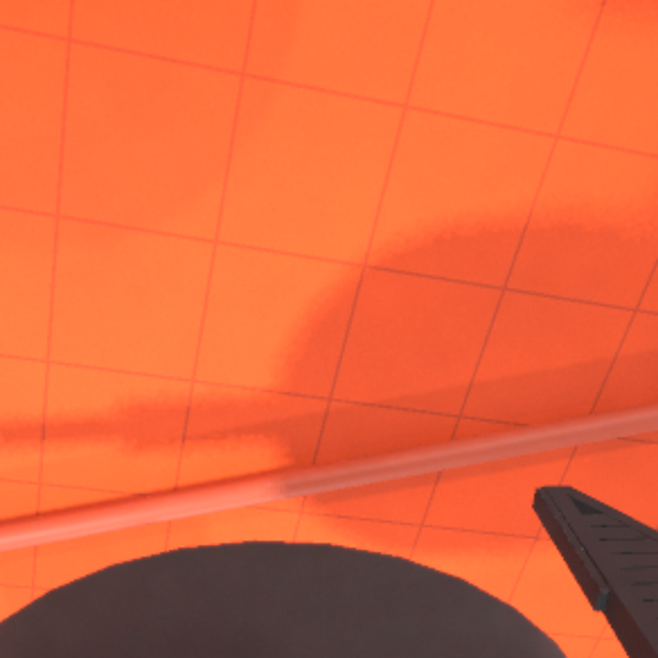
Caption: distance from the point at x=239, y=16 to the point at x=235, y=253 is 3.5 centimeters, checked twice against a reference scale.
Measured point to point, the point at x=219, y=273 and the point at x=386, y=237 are 2.9 centimeters apart.
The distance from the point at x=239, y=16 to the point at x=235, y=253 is 3.5 centimeters.
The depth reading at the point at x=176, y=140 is 11.5 centimeters.
